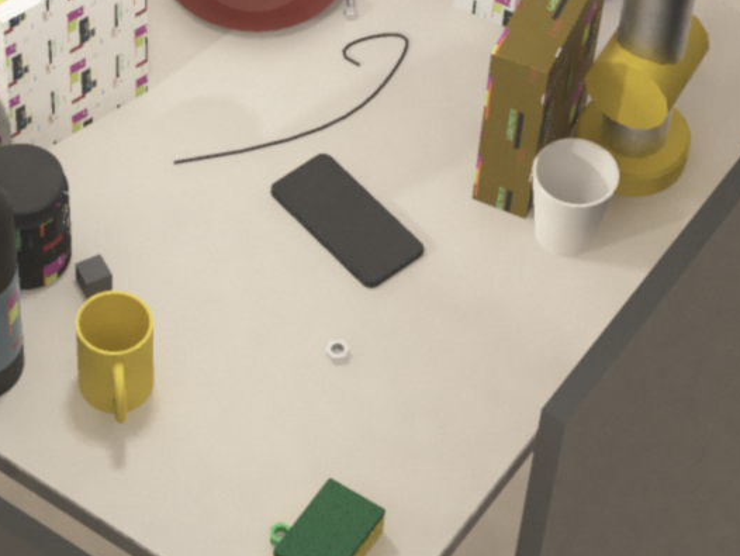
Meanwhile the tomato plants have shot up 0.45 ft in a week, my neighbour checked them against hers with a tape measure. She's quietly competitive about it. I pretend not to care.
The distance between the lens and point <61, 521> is 11 ft.
